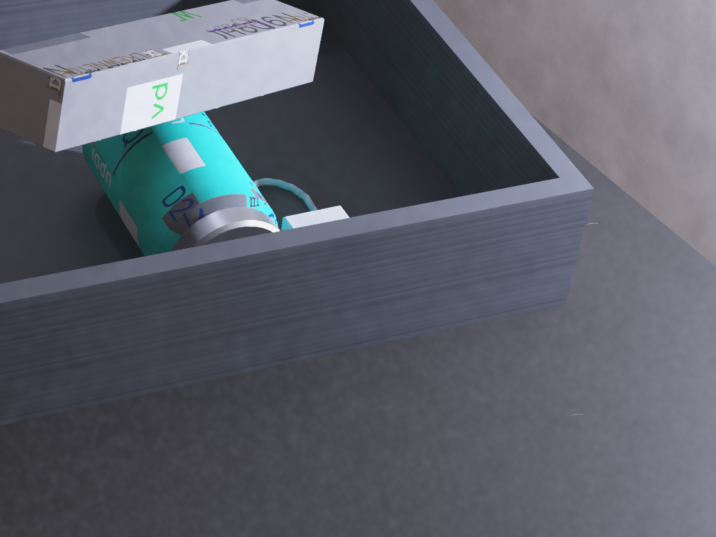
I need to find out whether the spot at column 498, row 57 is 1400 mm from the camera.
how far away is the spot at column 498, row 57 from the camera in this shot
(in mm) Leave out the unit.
1918
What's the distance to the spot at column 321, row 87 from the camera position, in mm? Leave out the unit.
1353
